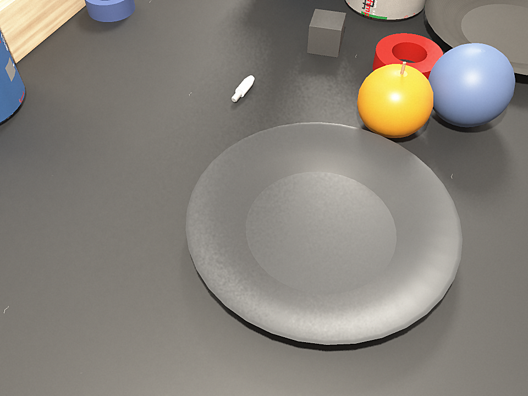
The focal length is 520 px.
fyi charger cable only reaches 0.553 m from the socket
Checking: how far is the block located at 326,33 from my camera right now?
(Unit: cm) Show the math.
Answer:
Real size: about 3.2 cm
Edges: (308, 30), (343, 35)
Size in the image = sqrt((343 - 308)^2 + (35 - 30)^2) = 35 px
Distance from the camera = focal length * real size / size in the image = 520 * 3.2 / 35 = 47.5 cm
